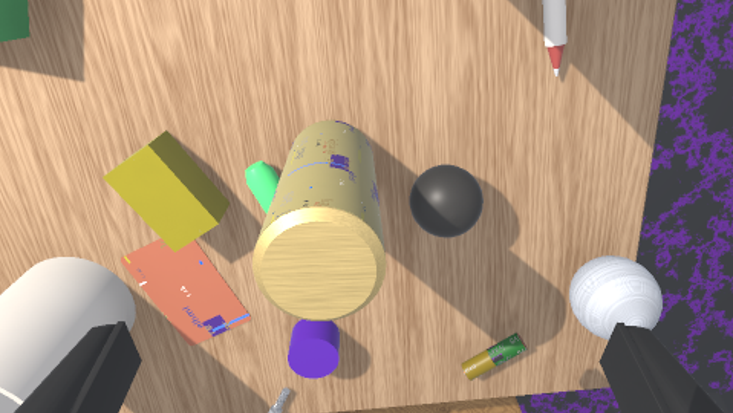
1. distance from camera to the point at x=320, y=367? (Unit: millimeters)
Approximately 353 millimeters.
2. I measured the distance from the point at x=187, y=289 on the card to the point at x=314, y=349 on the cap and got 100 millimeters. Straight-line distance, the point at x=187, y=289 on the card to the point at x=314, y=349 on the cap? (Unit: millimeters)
100 millimeters.
